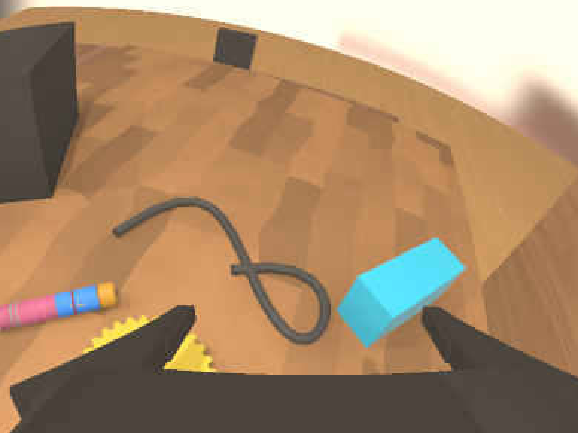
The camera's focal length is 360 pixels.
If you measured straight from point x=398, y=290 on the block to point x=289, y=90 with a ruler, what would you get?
About 28.8 centimetres.

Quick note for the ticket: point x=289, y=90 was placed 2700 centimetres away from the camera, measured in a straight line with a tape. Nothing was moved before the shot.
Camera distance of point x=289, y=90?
It looks closer to 38.5 centimetres, so I'd double-check that 2700 centimetres.

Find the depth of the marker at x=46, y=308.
Maybe 13.3 centimetres.

